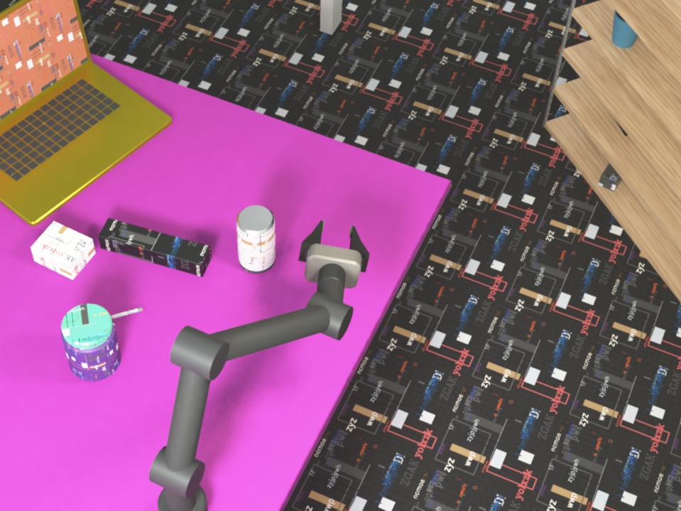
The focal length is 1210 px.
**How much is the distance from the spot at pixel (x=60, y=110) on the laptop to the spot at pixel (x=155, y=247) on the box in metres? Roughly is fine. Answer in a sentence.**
I get 0.4 m.

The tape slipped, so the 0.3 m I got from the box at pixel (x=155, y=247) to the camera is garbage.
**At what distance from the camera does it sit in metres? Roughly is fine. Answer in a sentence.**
I'd estimate 2.1 m.

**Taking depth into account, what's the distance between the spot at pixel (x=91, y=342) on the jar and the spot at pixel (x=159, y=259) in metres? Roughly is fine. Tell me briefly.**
About 0.3 m apart.

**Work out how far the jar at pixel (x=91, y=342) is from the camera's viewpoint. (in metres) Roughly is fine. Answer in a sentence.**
It's about 1.9 m away.

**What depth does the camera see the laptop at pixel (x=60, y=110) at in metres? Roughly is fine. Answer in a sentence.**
The laptop at pixel (x=60, y=110) sits about 2.4 m away.

